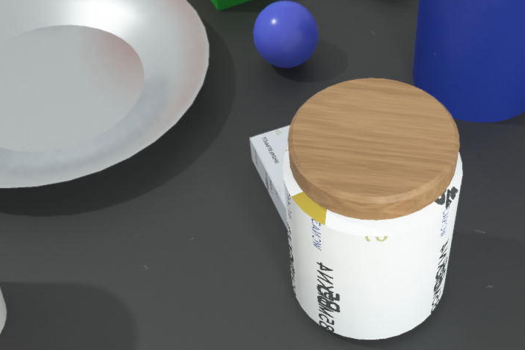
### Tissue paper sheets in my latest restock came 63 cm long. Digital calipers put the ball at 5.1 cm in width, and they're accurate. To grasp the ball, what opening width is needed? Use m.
0.051 m

